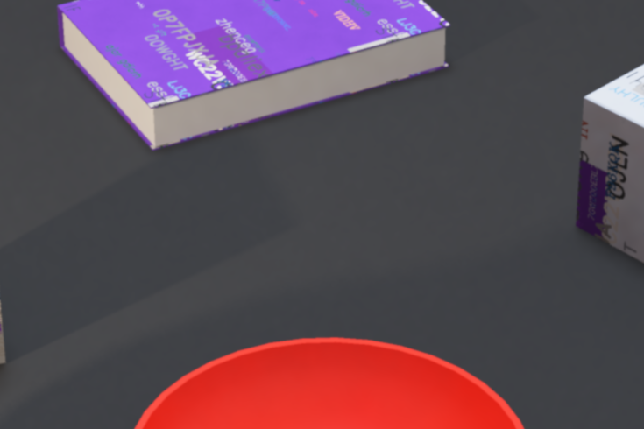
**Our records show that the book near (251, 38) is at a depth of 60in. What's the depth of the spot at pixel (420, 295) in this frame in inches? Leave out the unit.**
53.5

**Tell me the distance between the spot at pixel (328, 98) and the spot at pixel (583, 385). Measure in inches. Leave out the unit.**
12

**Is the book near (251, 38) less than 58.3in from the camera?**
no

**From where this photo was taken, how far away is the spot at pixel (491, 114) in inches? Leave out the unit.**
59.4

